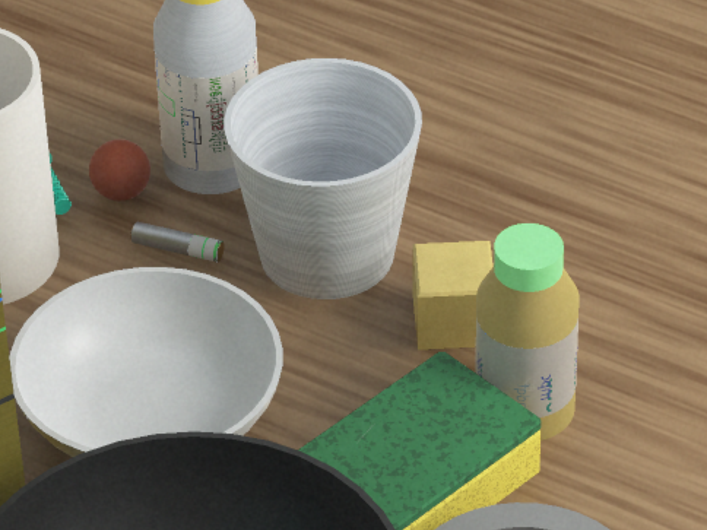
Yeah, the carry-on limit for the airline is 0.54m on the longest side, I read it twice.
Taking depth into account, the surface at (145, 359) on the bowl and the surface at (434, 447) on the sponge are 0.16m apart.
